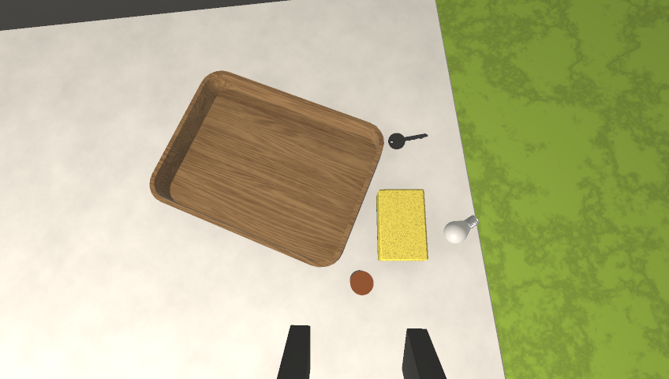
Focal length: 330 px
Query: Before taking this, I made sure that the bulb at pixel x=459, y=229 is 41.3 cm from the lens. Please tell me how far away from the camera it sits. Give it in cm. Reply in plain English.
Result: That's given as 41.3 cm.
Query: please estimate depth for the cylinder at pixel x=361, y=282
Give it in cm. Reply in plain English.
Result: It's 35.9 cm away.
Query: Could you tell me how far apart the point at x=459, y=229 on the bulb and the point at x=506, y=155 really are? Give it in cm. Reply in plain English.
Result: 83.4 cm
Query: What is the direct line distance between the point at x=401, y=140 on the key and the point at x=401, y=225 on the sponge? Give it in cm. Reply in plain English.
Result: I get 12.9 cm.
